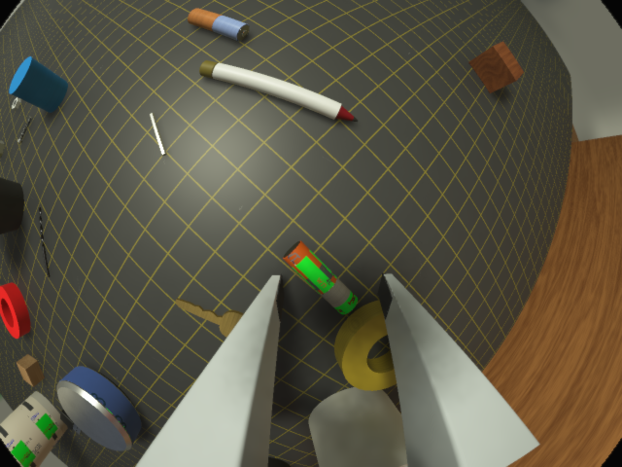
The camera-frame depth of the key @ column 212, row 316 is 12.7 cm.
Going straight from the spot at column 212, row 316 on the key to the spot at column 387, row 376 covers 12.3 cm.
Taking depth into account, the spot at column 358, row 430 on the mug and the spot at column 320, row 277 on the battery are 10.5 cm apart.
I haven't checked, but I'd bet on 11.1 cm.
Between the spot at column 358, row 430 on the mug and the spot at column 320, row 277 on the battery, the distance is 10.5 cm.
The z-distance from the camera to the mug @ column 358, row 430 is 10.7 cm.
